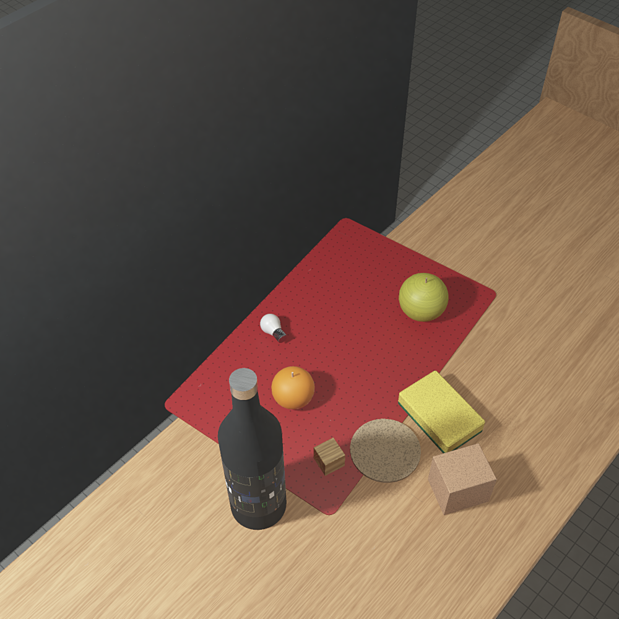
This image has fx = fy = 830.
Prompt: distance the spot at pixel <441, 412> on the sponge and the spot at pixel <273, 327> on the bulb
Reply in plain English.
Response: Taking depth into account, the spot at pixel <441, 412> on the sponge and the spot at pixel <273, 327> on the bulb are 288 millimetres apart.

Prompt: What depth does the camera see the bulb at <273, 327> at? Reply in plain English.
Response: The bulb at <273, 327> sits 1273 millimetres from the camera.

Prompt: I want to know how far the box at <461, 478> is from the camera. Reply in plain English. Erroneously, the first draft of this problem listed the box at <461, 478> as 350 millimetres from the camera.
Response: Measured from the camera, the box at <461, 478> is 1067 millimetres away.

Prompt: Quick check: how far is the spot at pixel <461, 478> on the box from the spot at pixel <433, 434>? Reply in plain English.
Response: In the real scene, the spot at pixel <461, 478> on the box and the spot at pixel <433, 434> are separated by 104 millimetres, point to point.

